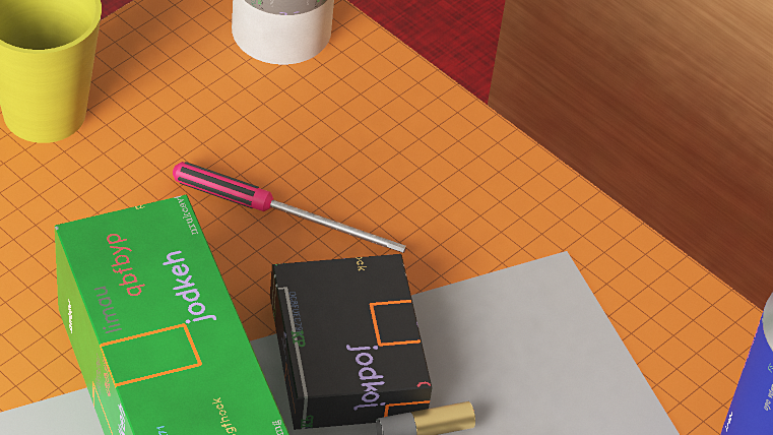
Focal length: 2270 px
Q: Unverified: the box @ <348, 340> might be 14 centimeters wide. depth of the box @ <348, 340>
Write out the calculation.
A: Actual size ≈ 7.5 cm
Edge pixels: (279, 351), (417, 326)
Apparent size = √((417 − 279)² + (351 − 326)²) = 140 px
Distance from the camera = focal length × actual size ÷ apparent size = 2270 × 7.5 ÷ 140 = 121.6 cm
